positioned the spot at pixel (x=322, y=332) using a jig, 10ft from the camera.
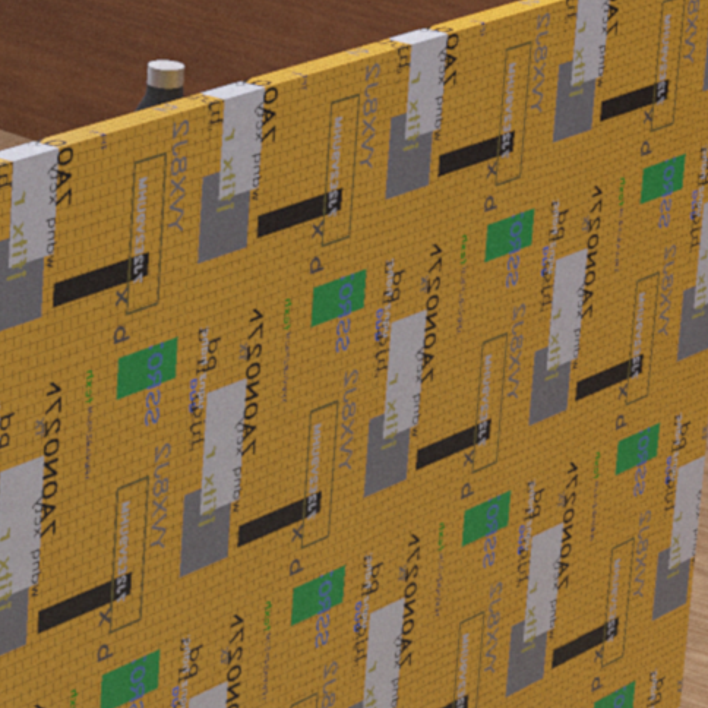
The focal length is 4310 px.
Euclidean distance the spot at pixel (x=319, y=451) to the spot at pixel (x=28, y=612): 1ft
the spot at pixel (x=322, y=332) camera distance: 10ft
